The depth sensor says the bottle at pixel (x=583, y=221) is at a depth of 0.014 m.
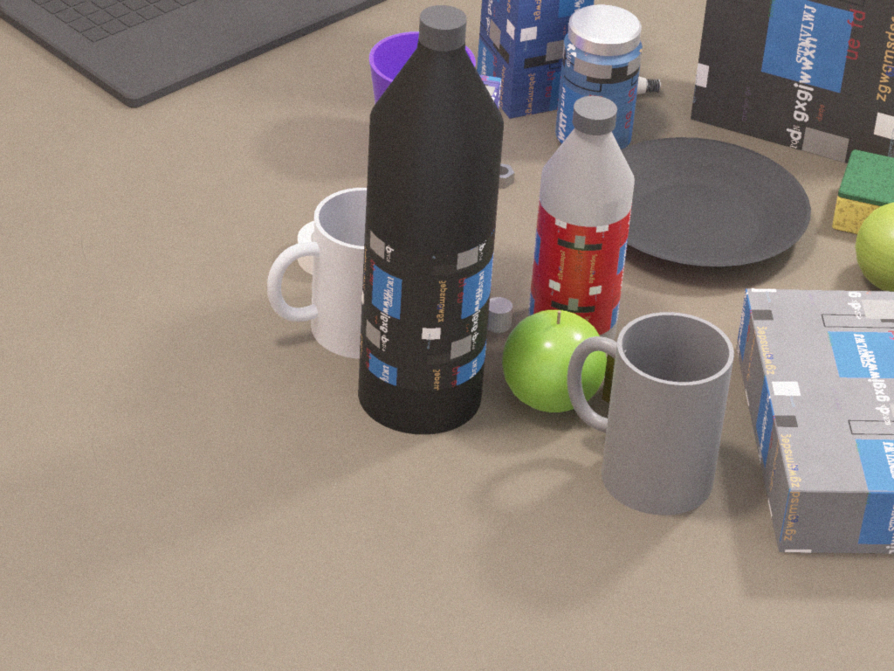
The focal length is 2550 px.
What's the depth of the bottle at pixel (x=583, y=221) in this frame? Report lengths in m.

It looks closer to 1.78 m, so I'd double-check that 0.014 m.

